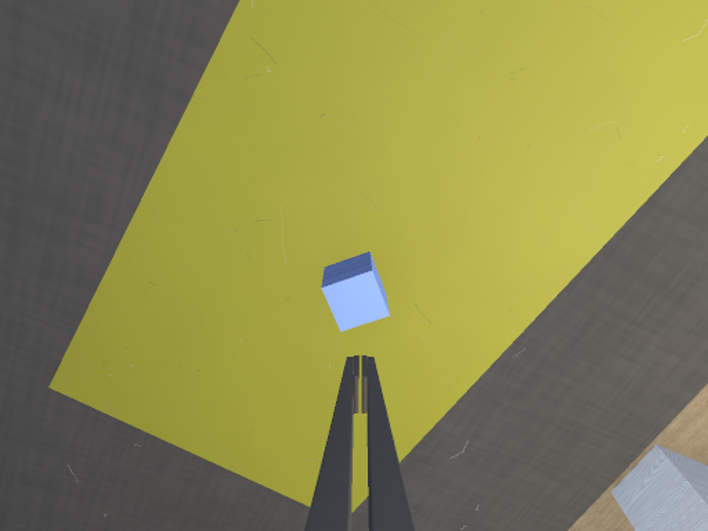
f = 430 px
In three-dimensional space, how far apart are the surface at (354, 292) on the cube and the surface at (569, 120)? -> roughly 0.153 meters
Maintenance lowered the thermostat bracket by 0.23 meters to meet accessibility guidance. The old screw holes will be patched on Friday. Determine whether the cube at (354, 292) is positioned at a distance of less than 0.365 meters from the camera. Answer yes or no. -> yes
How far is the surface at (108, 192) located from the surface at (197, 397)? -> roughly 0.152 meters
